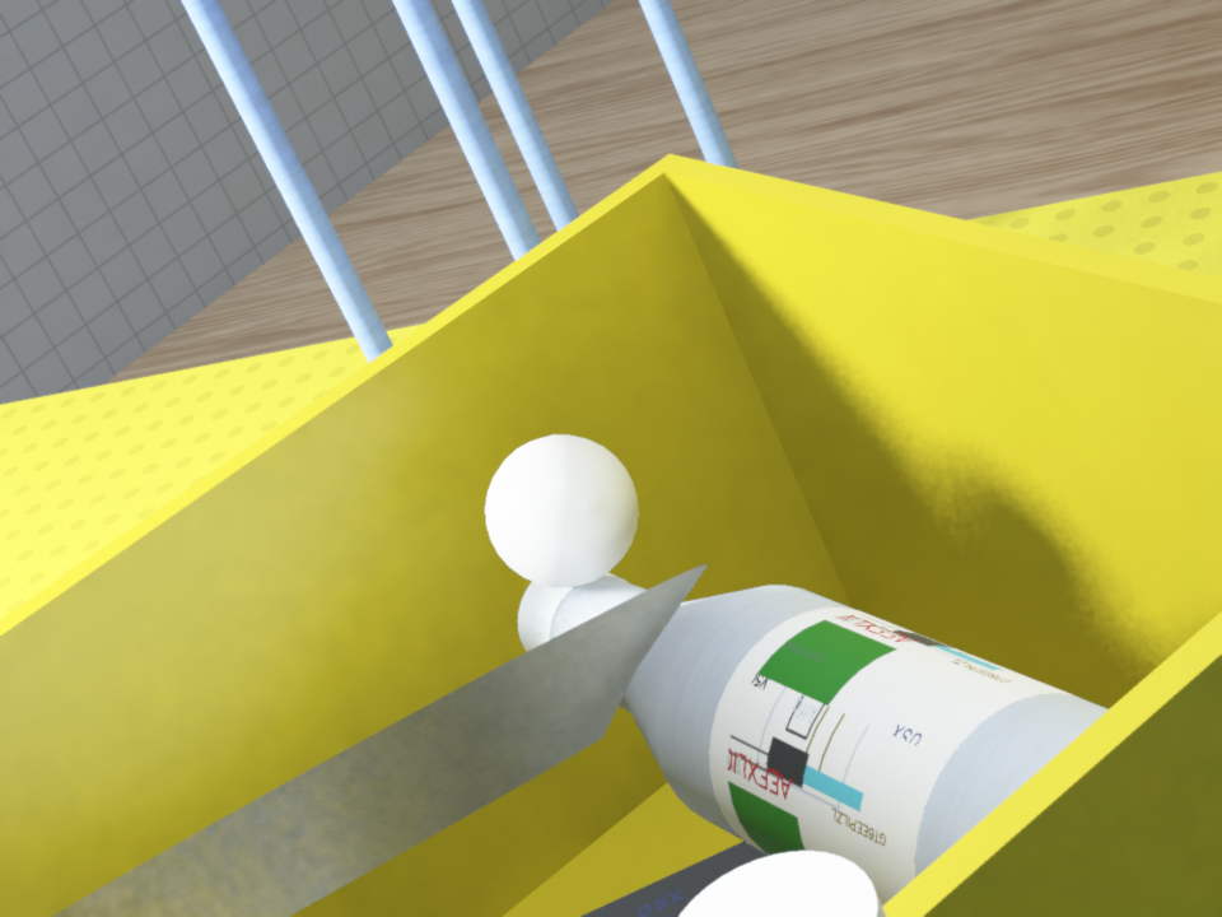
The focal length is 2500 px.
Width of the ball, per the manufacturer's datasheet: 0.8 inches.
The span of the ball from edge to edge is 0.8 inches.
